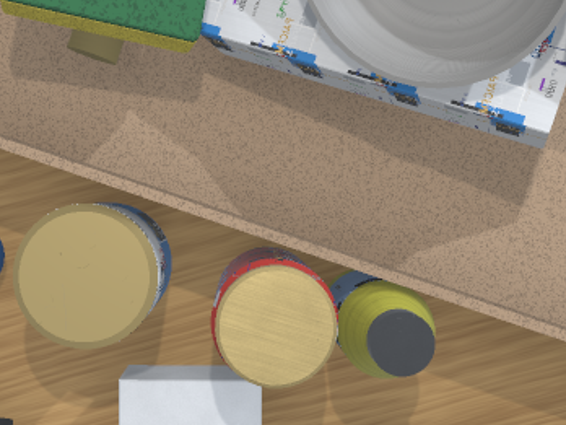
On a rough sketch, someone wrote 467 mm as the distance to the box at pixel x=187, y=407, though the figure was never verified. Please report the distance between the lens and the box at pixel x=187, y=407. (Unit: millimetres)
544 mm

